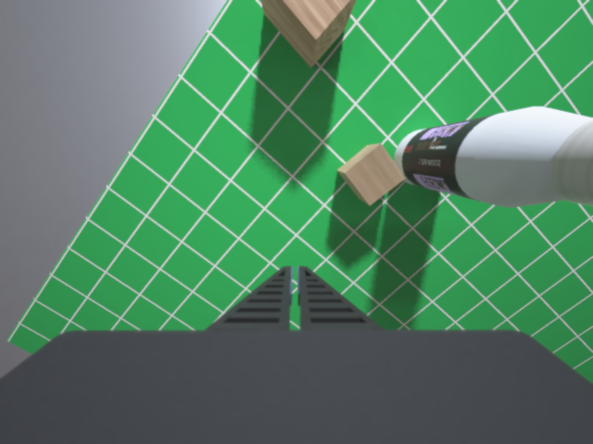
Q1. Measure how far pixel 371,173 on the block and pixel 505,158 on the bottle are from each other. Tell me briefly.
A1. I'd say 7.8cm.

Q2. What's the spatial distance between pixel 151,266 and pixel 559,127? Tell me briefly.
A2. I get 28.4cm.

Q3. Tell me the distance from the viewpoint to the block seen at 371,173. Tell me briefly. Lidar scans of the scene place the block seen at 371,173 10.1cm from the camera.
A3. It's 10.1cm away.

